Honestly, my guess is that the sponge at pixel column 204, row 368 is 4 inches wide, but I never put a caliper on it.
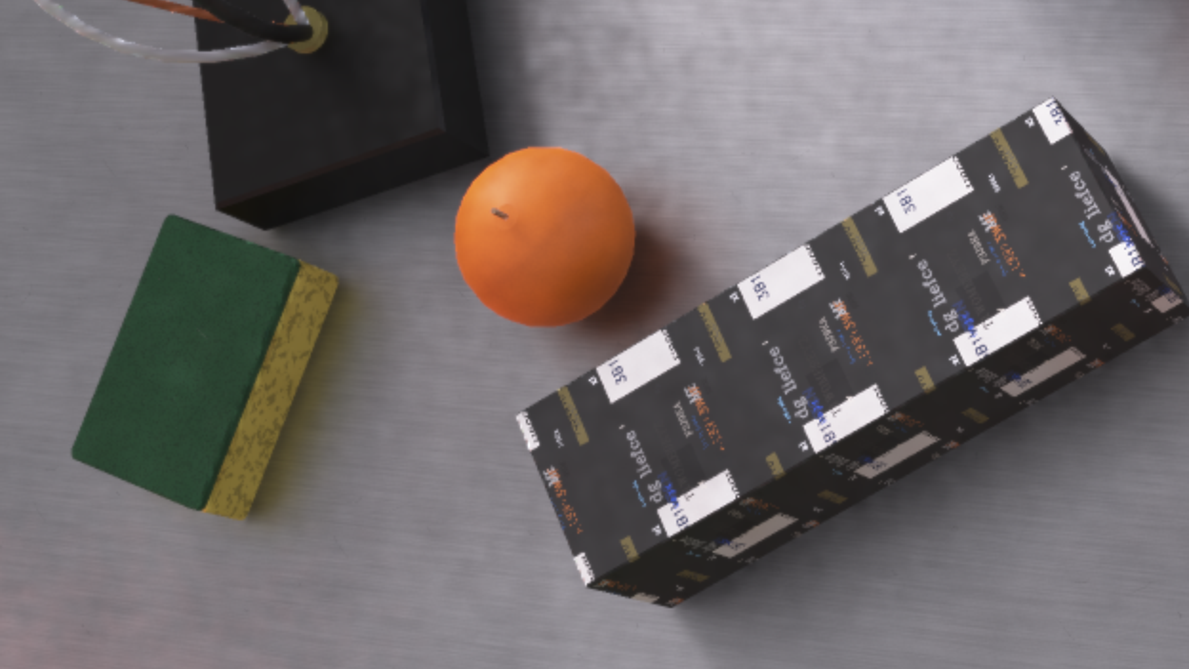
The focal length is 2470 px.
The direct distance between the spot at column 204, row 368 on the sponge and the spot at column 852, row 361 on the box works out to 12 inches.
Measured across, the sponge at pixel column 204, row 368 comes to 3.1 inches.
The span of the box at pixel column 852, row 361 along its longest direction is 9.4 inches.
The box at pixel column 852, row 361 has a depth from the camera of 34.5 inches.
